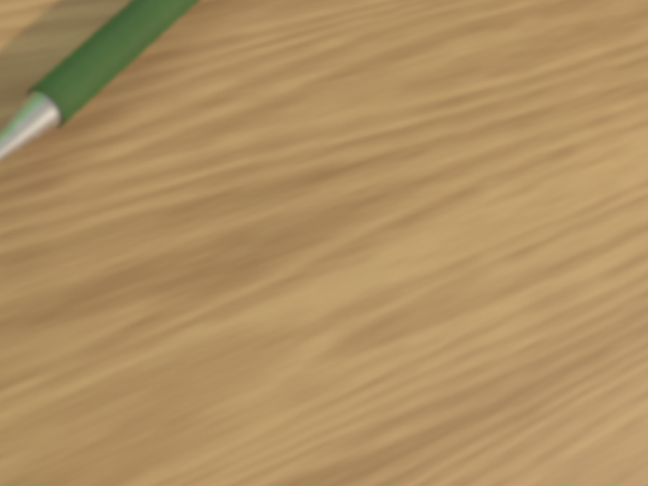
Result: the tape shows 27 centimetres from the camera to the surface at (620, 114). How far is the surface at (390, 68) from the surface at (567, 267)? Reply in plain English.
I get 6.4 centimetres.
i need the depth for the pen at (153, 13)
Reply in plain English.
19.4 centimetres from the camera.
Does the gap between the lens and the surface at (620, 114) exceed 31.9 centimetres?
nope
